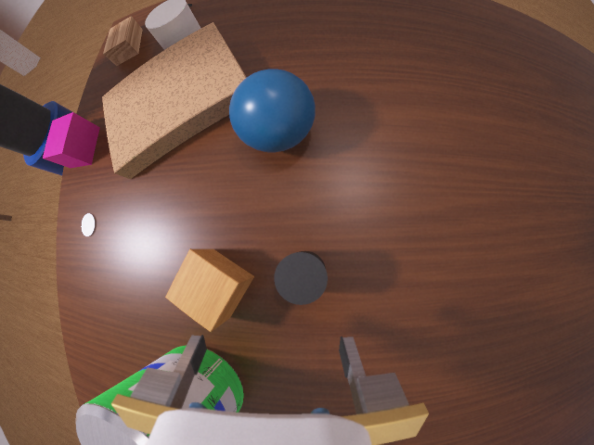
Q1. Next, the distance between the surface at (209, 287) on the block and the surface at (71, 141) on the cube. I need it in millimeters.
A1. 201 millimetres

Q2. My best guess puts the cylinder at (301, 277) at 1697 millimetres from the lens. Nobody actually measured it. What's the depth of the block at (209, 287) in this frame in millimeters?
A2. 145 millimetres

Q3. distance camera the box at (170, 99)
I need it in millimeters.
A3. 176 millimetres

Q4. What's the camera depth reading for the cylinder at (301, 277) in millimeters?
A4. 135 millimetres

